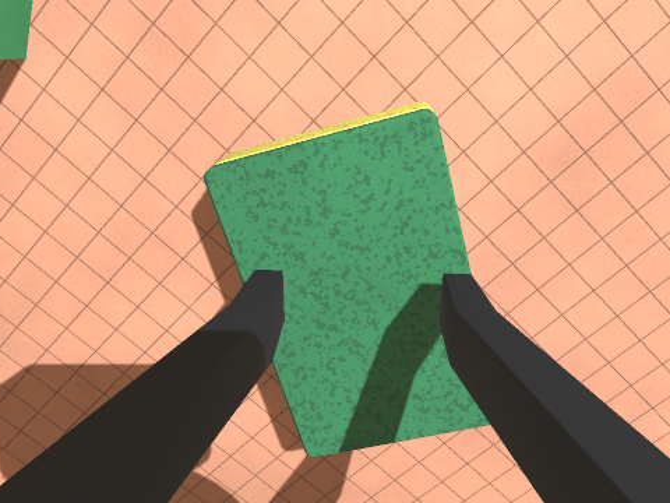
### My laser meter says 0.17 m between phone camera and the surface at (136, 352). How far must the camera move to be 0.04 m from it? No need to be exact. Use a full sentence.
It works out to 0.13 m.

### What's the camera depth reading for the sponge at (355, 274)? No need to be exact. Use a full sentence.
The range from the camera to the sponge at (355, 274) is 0.13 m.

